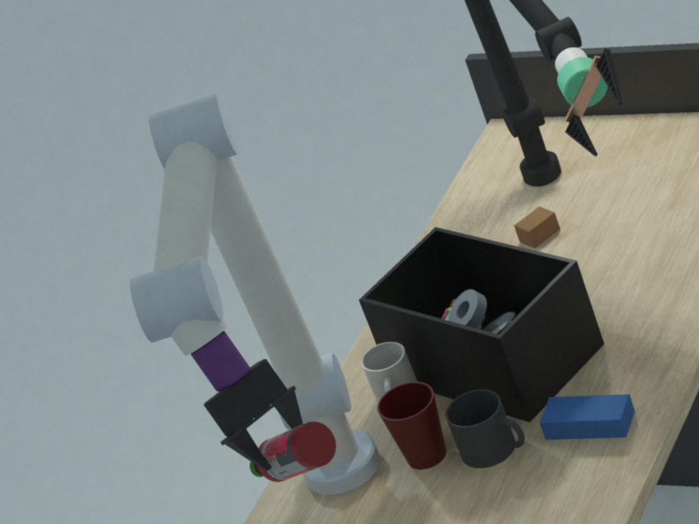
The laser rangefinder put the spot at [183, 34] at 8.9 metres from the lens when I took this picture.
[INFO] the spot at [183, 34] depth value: 8.9 metres.
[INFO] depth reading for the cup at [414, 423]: 4.44 metres.
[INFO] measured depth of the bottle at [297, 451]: 3.89 metres.
